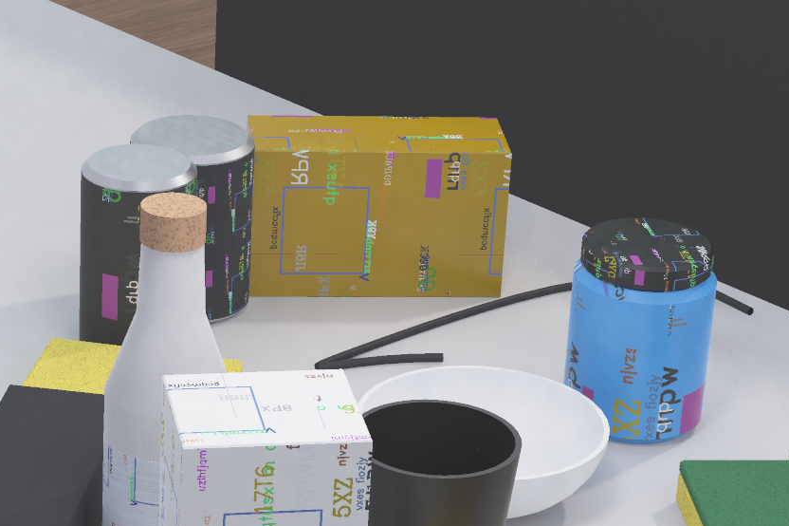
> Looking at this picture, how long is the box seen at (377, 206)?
0.16 m
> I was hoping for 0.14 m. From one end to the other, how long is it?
0.16 m
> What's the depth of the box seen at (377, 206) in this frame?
1.78 m
